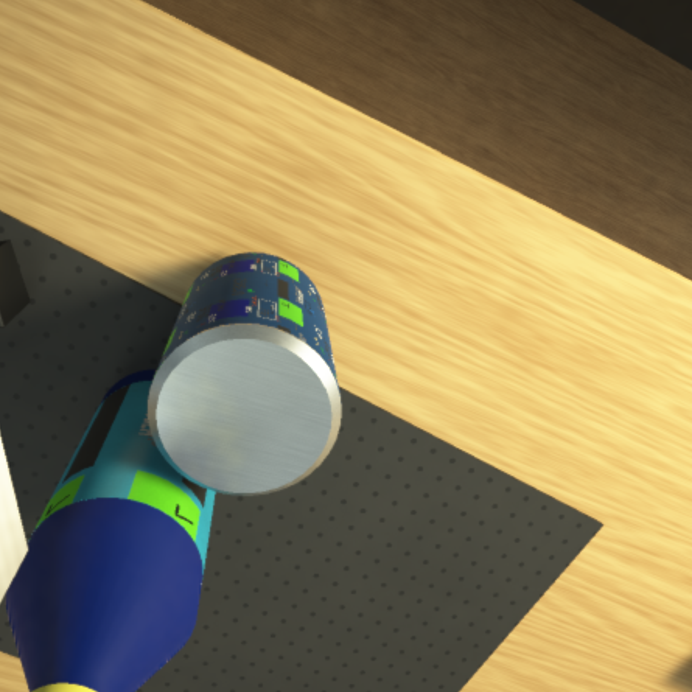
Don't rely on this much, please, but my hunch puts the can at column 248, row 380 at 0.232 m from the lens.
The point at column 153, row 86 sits 0.313 m from the camera.
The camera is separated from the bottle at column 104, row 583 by 0.229 m.
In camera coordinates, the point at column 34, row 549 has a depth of 0.239 m.
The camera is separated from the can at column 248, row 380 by 0.251 m.
